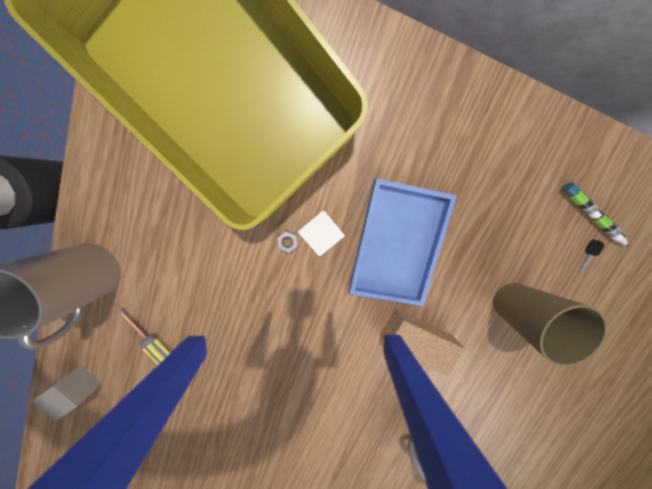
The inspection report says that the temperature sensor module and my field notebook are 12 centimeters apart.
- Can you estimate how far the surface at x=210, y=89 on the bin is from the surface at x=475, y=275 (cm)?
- 44 centimeters.
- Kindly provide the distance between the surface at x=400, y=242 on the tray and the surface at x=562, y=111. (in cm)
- 27 centimeters.
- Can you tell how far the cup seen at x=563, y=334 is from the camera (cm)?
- 33.5 centimeters.
